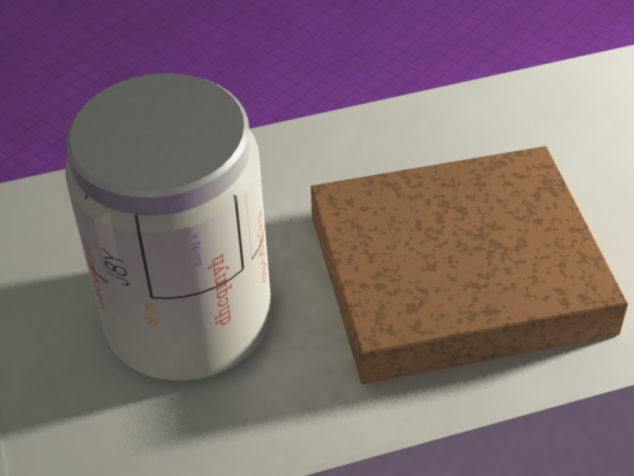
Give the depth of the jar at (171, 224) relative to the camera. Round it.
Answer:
Roughly 0.51 metres.
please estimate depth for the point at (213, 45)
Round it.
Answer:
Roughly 1.56 metres.
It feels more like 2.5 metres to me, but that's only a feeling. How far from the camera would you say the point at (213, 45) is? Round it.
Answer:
Roughly 1.56 metres.
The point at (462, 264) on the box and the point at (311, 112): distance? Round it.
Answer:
Roughly 0.87 metres.
